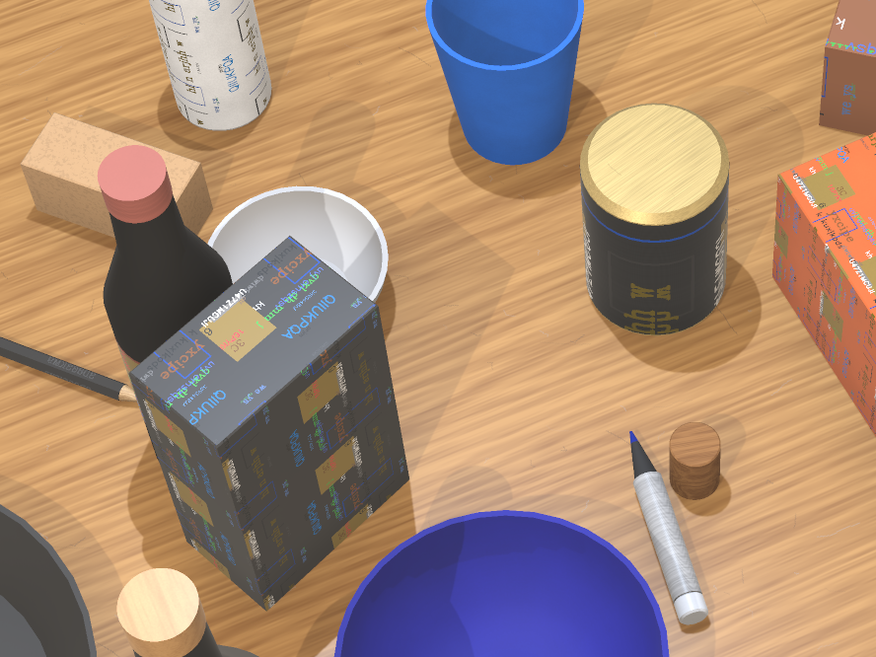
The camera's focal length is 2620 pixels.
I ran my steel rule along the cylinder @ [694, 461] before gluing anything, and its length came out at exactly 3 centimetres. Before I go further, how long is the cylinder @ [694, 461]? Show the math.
Actual size ≈ 3.0 cm (from the question)
There's nothing to calculate: the length is 3.0 cm.
